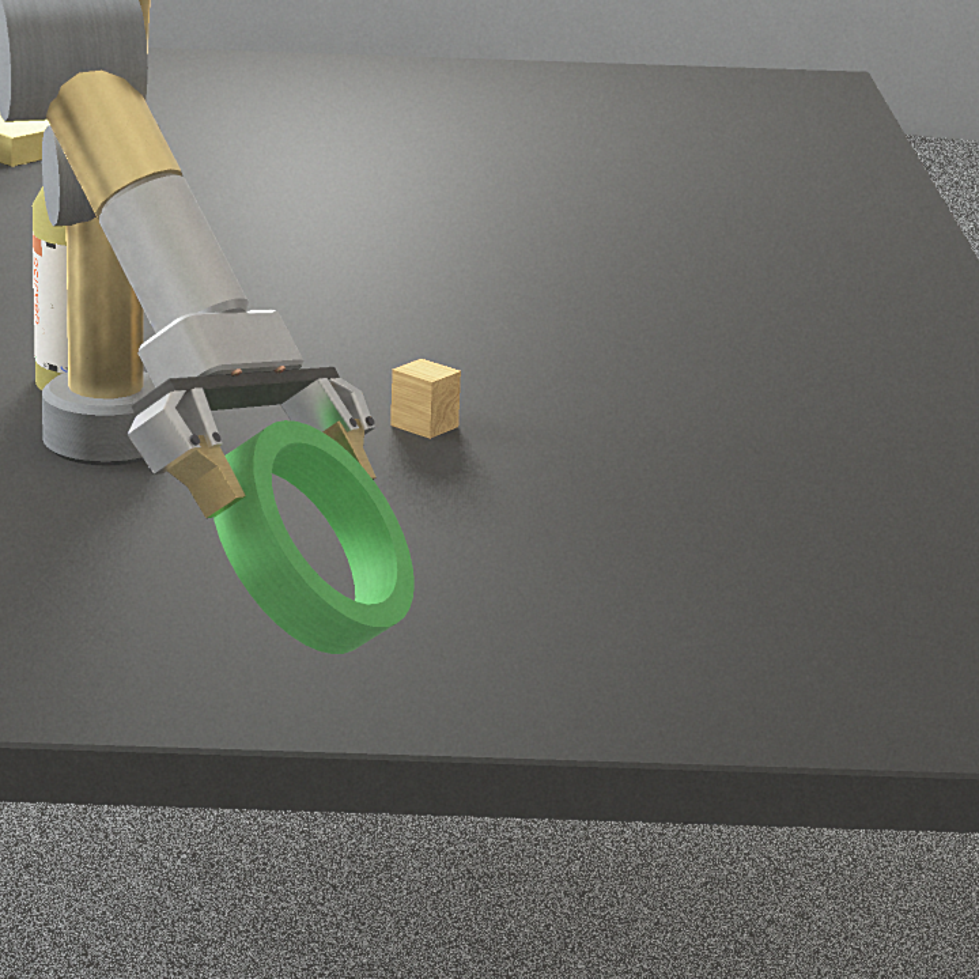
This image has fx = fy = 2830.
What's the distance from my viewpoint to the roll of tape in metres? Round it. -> About 1.2 m
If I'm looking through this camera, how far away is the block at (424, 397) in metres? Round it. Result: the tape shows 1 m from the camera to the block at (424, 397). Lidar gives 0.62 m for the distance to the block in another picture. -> 1 m
